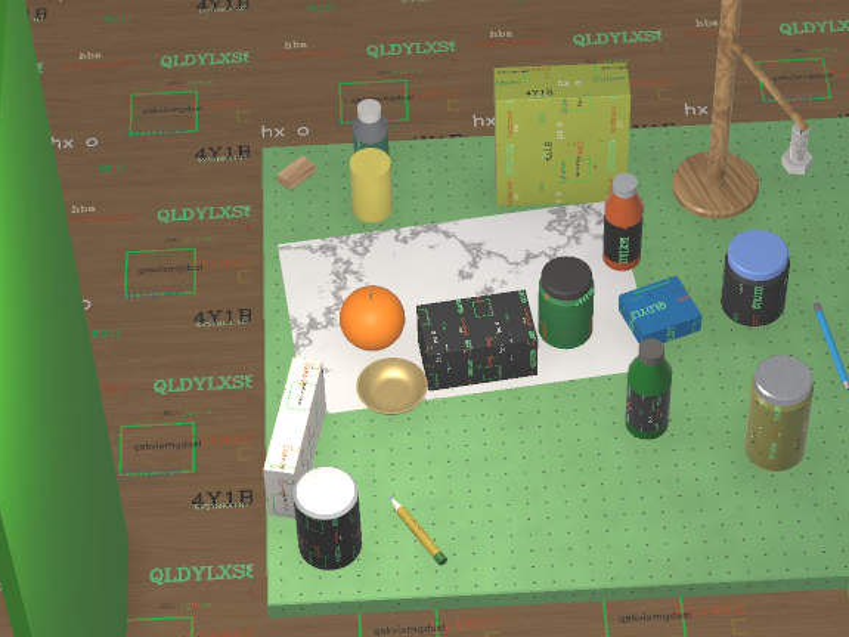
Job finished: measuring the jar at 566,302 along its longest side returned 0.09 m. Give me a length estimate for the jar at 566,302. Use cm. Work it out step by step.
Actual span = 9.0 cm (as stated)
So the length is 9.0 cm.
